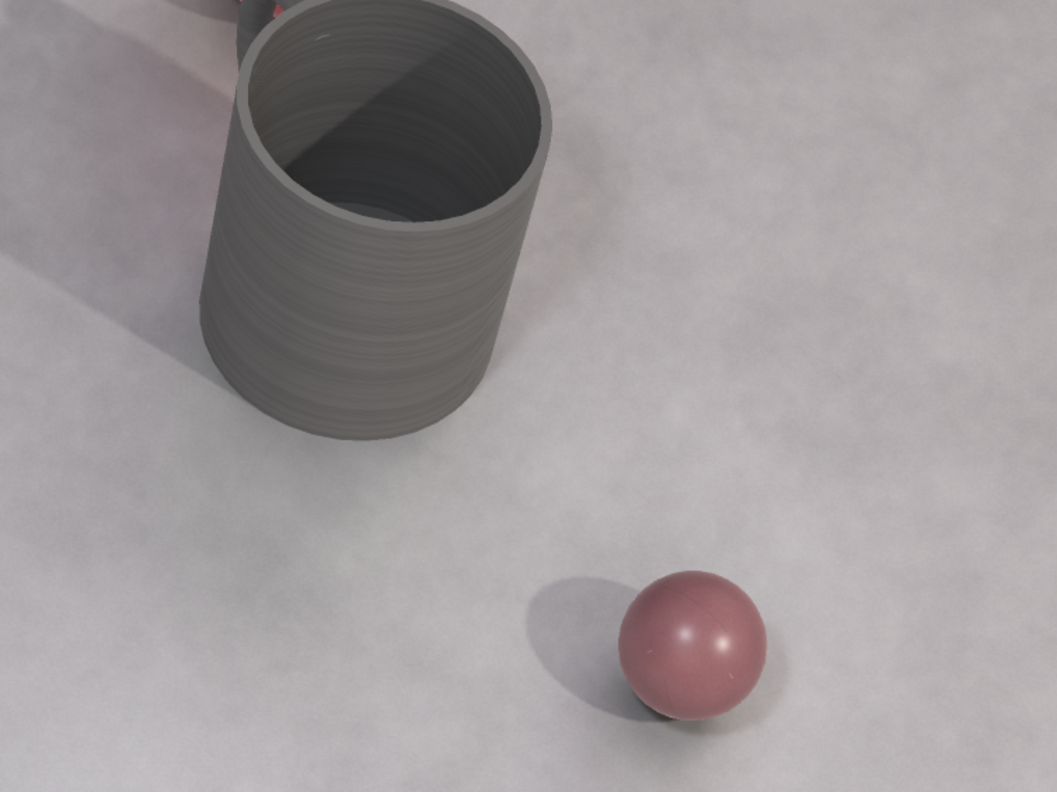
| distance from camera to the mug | 106.8 cm |
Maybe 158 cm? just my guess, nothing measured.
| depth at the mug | 106.8 cm |
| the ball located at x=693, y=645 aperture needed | 3.9 cm |
